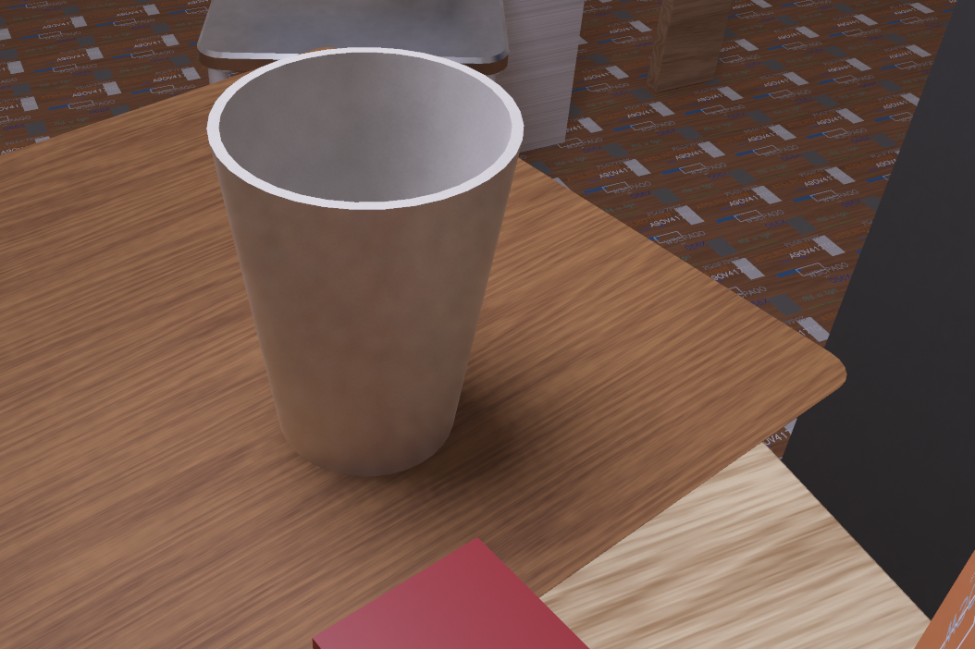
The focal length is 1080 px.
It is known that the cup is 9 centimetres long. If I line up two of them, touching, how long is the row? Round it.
18 centimetres
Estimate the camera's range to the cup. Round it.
Around 20 centimetres
